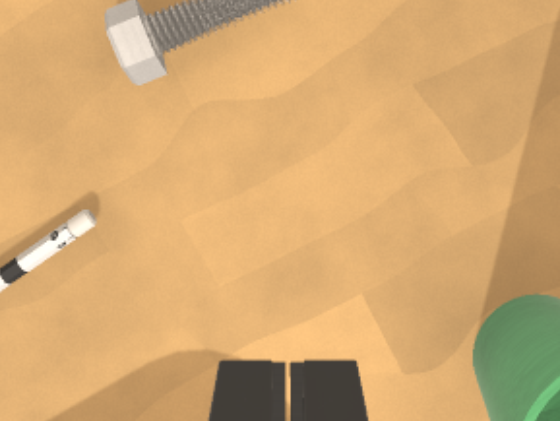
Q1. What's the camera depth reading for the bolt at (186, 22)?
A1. It's roughly 32.2cm from the lens.

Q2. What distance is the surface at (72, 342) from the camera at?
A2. It's roughly 35.9cm from the lens.

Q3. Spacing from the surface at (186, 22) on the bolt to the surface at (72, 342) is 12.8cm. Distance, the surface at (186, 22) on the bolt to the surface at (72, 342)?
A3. Straight line: 12.8cm.

